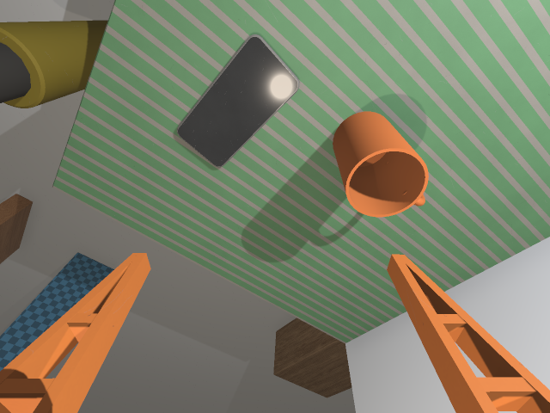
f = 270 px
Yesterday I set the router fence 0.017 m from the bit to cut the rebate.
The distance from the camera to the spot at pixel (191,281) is 1.537 m.
